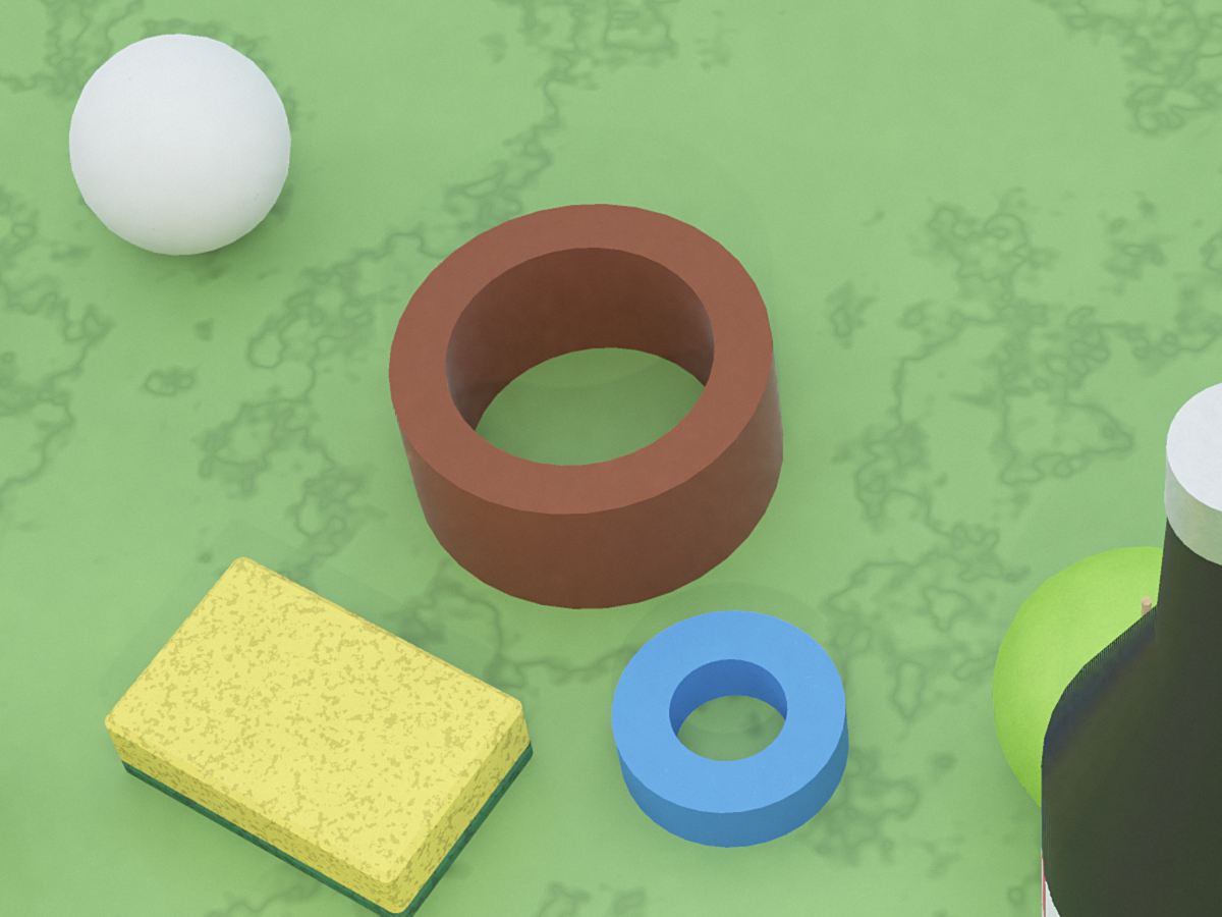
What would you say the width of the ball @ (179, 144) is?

6.5 cm.

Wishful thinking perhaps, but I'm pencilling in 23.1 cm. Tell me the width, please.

6.5 cm.

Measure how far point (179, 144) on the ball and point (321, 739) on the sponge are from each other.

19.5 cm.

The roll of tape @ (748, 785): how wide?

6.2 cm.

